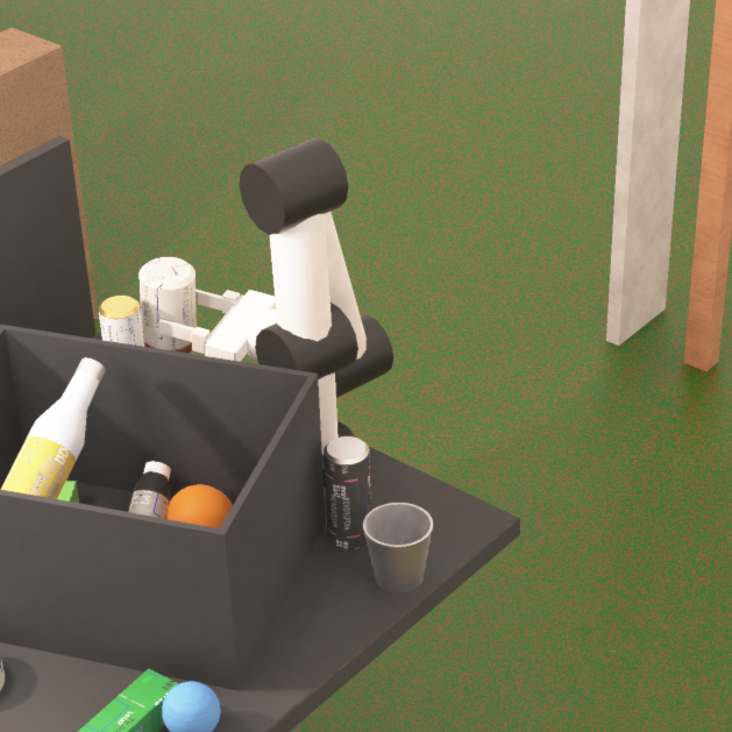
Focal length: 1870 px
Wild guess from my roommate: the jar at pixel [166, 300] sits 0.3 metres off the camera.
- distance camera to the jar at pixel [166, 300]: 2.4 metres
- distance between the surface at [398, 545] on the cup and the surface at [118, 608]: 0.3 metres
